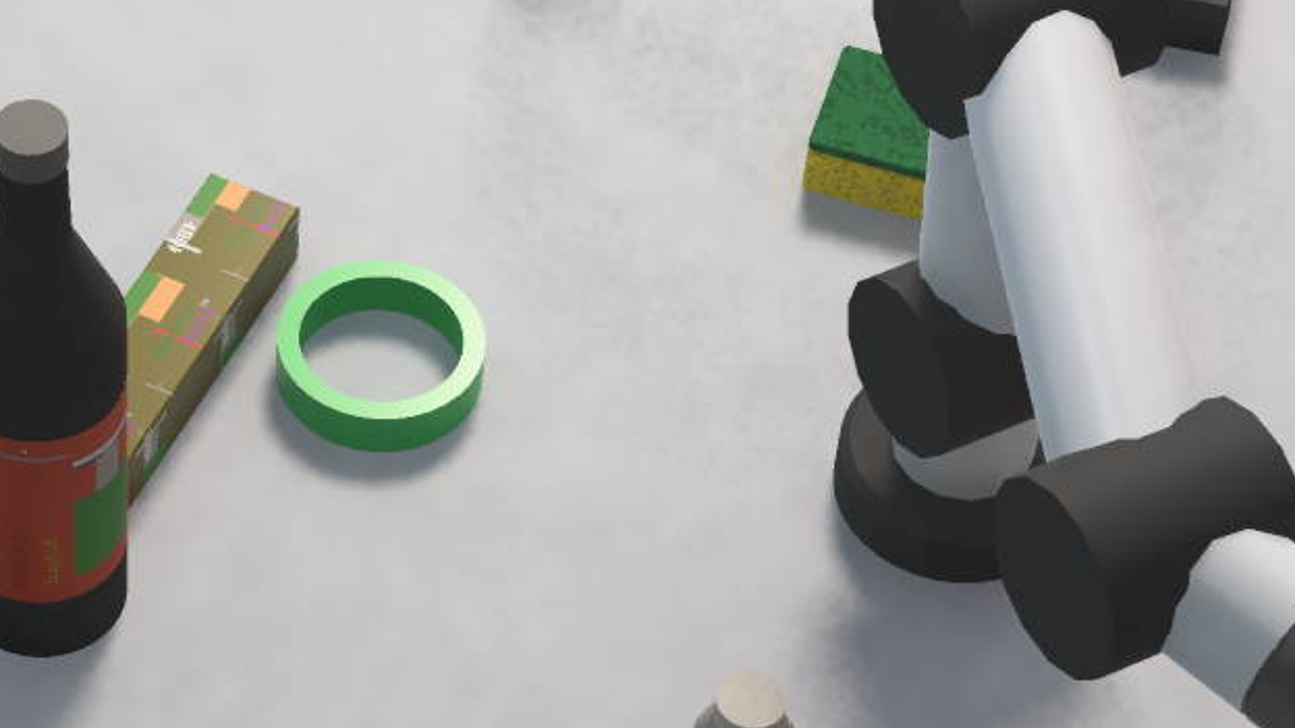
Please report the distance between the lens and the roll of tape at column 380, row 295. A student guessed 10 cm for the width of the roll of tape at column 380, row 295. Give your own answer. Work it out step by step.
Real span ≈ 9.5 cm
Opposite edges: (277, 355), (484, 355)
Span in the image = 484 - 277 = 207 px
Focal length ≈ 4820 px
Distance from the camera = focal length * real span / span in the image = 4820 * 9.5 / 207 = 221.2 cm
